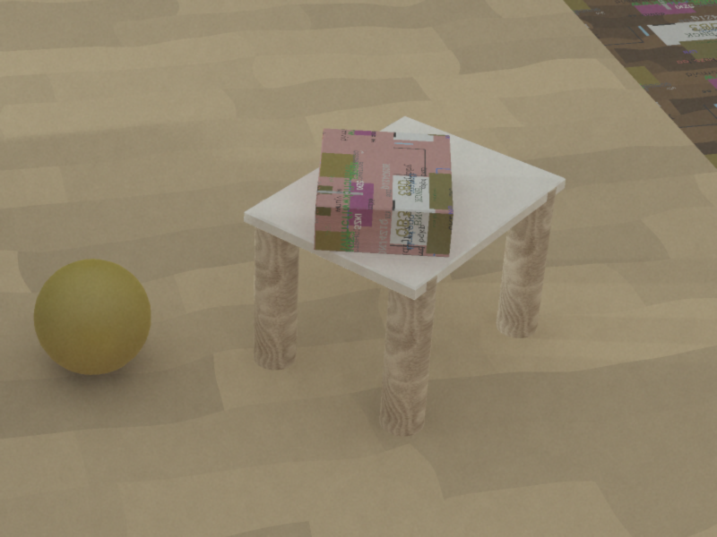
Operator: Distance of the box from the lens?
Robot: 31.5 inches
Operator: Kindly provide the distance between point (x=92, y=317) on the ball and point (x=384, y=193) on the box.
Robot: 7 inches
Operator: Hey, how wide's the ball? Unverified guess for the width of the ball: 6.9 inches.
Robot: 2.6 inches
